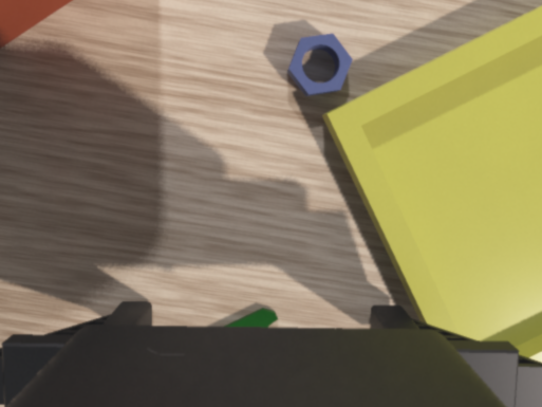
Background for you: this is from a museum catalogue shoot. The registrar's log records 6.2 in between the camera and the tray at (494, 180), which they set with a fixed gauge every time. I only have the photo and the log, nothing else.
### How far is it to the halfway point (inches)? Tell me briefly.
Going by the figure you gave, it's 3.1 in.

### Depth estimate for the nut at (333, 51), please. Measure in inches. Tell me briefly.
Depth: 5.8 in.

